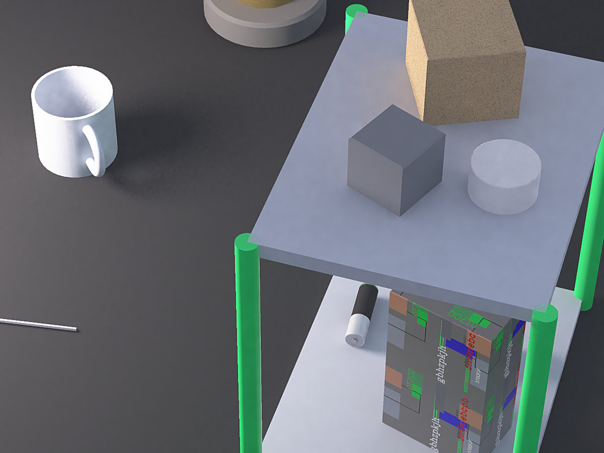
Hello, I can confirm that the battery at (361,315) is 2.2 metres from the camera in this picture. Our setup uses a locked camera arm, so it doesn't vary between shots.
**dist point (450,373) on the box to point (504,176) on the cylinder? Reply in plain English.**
Straight line: 0.26 metres.

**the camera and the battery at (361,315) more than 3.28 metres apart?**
No

